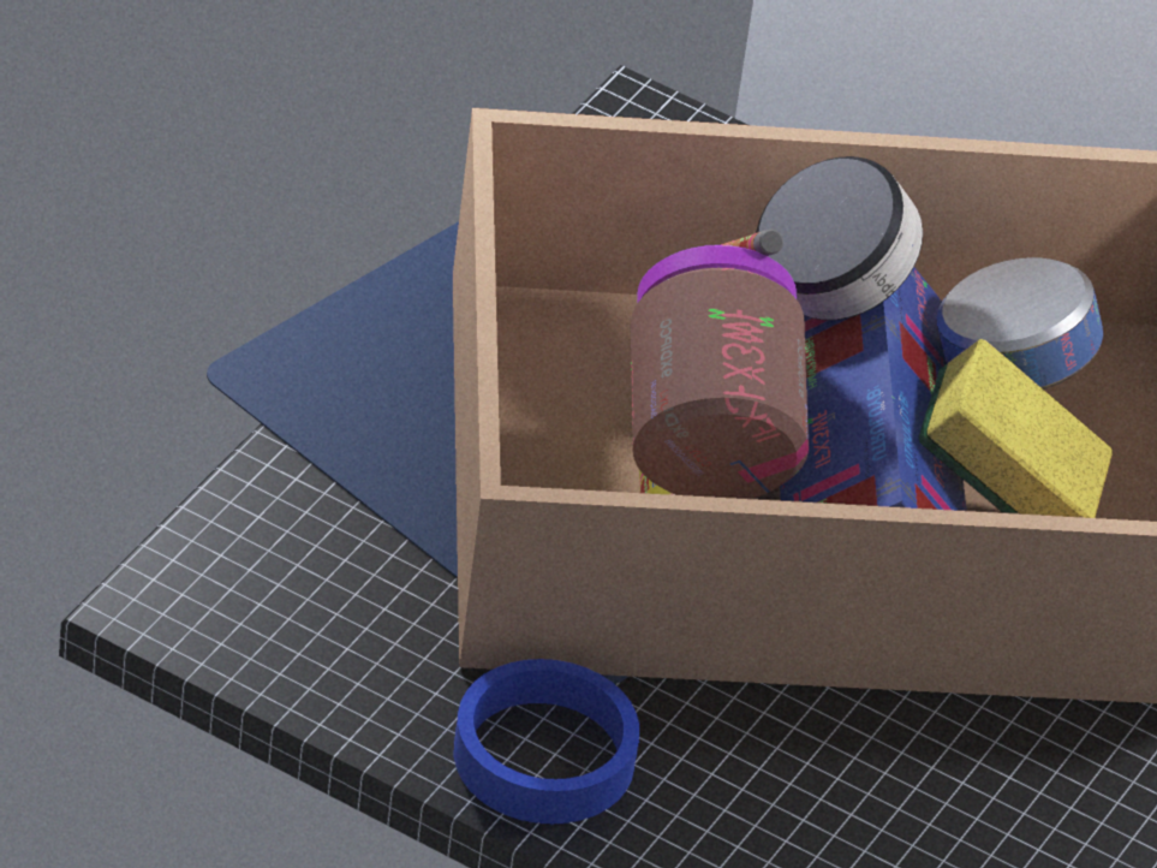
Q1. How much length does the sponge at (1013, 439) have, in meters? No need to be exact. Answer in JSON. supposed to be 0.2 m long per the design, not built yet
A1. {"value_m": 0.1}

